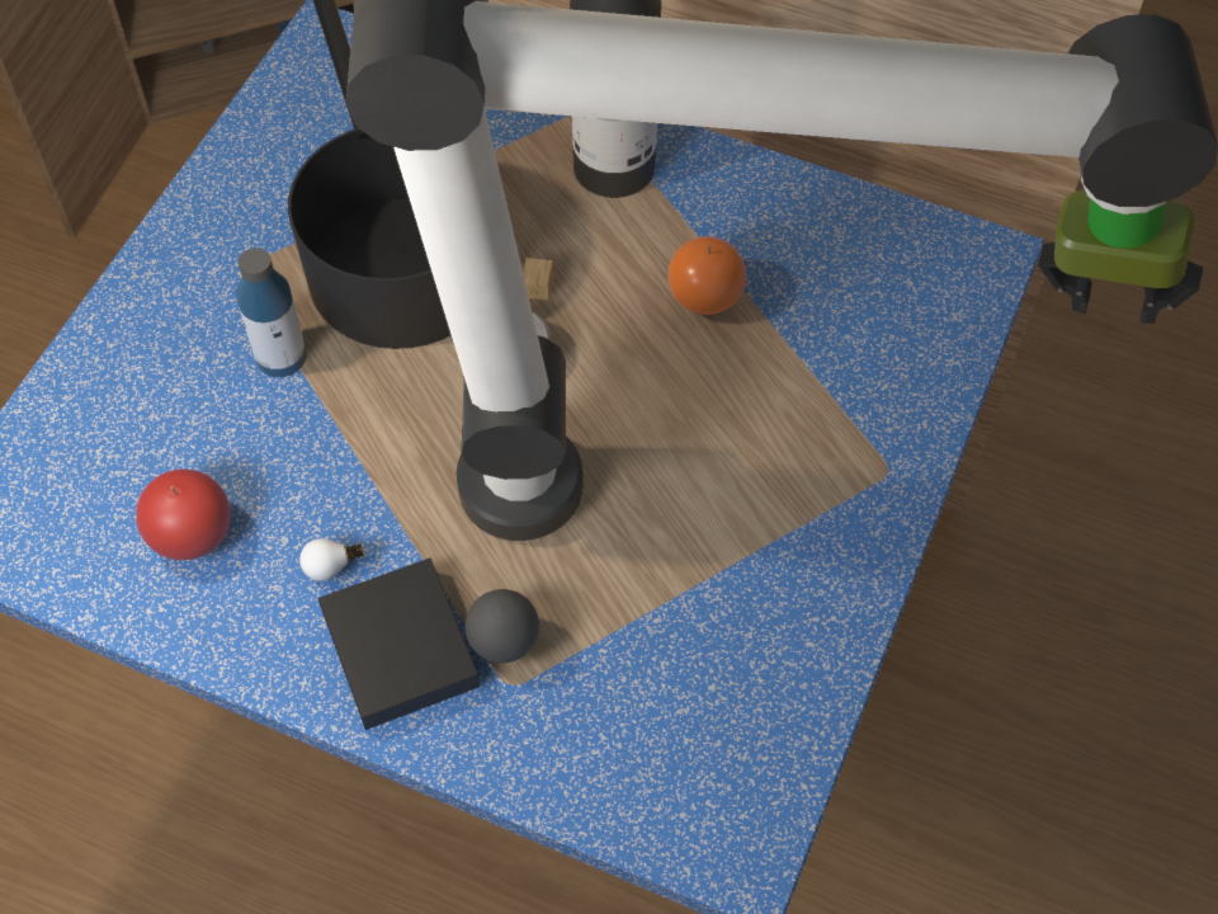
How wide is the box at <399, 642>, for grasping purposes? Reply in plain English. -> Width-wise, the box at <399, 642> comes in at 0.11 meters.
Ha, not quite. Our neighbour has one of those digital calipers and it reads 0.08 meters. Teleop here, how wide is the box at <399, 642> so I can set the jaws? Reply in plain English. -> The box at <399, 642> measures 0.08 meters across.
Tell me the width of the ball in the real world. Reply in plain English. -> Width-wise, the ball comes in at 0.05 meters.
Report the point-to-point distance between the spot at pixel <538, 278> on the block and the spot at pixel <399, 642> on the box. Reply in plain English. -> A string stretched from the spot at pixel <538, 278> on the block to the spot at pixel <399, 642> on the box would measure 0.32 meters.
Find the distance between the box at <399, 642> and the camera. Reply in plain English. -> The box at <399, 642> sits 1.13 meters from the camera.
